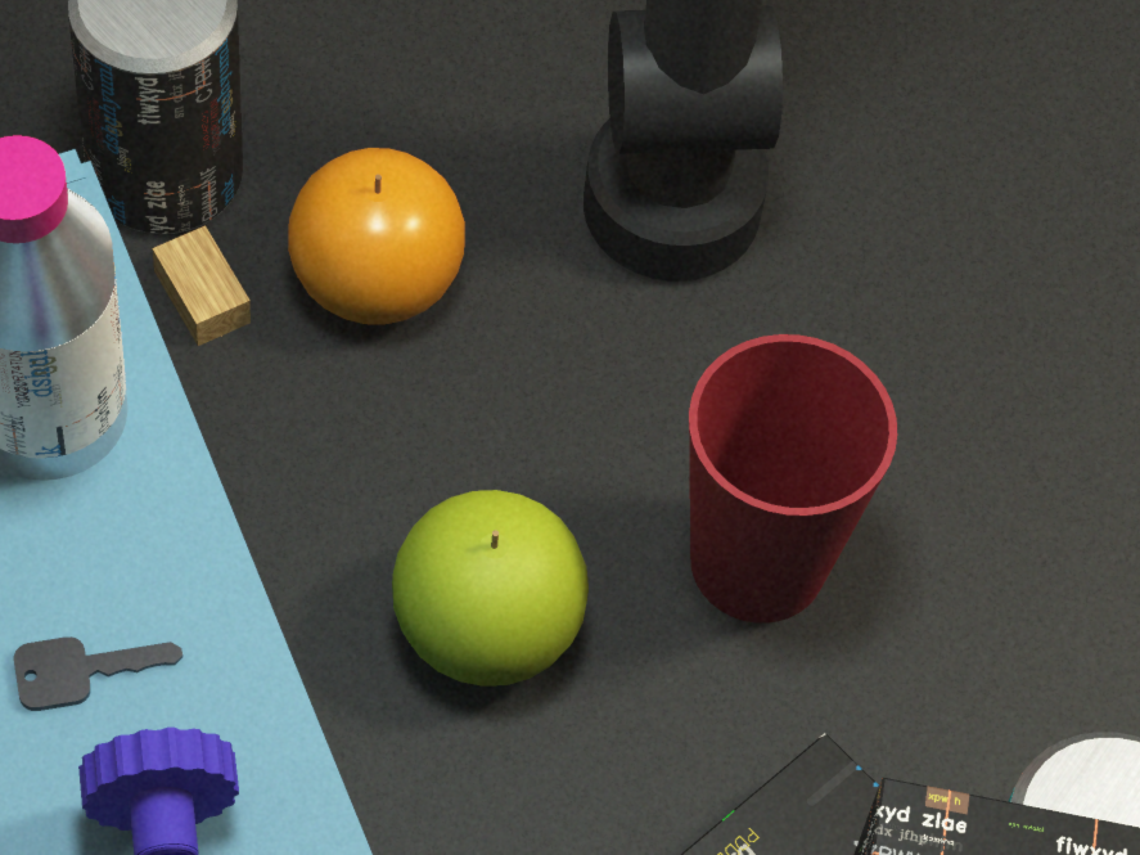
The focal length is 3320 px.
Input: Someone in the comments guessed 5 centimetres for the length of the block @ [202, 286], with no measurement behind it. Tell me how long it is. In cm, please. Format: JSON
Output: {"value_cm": 4}
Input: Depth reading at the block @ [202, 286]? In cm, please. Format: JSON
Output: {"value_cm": 135}
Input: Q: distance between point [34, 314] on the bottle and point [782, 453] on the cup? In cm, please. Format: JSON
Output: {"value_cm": 38}
